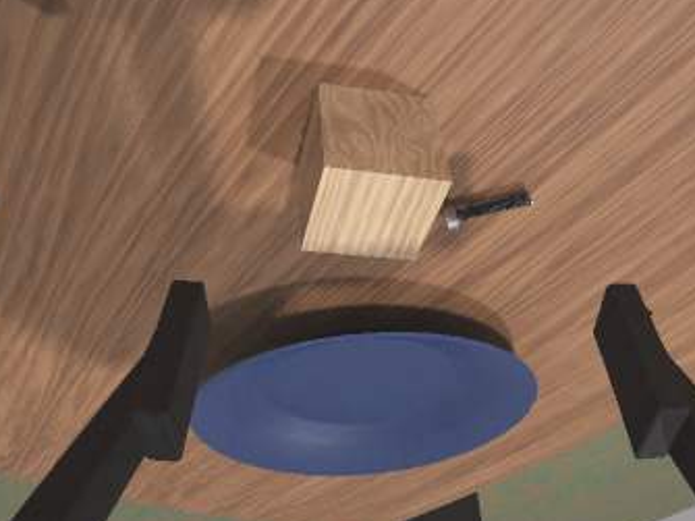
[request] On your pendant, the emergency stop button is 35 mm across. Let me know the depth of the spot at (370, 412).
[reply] 379 mm
